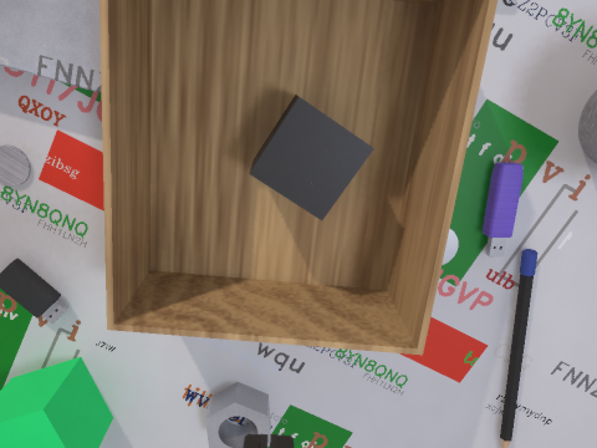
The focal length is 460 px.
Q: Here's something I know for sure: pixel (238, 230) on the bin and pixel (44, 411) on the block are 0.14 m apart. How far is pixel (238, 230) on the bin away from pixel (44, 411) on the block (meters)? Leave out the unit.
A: 0.14
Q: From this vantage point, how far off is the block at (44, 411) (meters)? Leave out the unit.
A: 0.235
